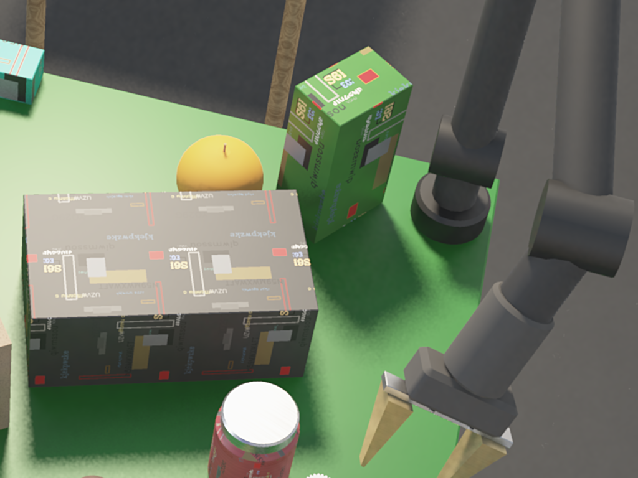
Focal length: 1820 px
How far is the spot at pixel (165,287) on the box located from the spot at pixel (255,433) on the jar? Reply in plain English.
It comes to 0.16m.
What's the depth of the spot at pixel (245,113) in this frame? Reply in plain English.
Somewhere near 2.78m.
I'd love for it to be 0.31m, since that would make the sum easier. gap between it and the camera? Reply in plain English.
About 2.78m from the camera.
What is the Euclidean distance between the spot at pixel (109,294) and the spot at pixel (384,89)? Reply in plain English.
Roughly 0.32m.
